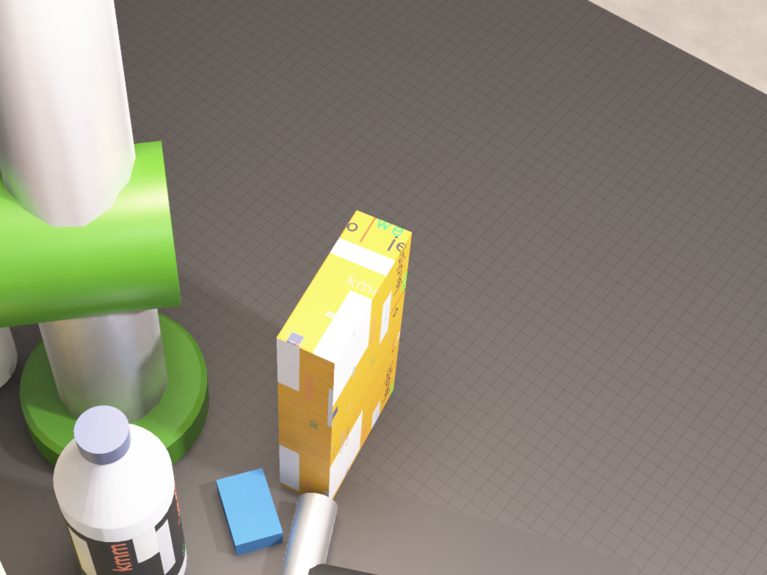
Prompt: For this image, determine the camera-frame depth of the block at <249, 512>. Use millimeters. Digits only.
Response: 863

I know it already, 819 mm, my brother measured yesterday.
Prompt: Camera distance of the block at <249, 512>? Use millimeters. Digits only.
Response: 819

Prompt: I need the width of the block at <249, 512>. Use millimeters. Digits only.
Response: 31

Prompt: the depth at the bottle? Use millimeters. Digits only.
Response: 697

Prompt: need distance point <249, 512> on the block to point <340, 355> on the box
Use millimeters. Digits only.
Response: 166

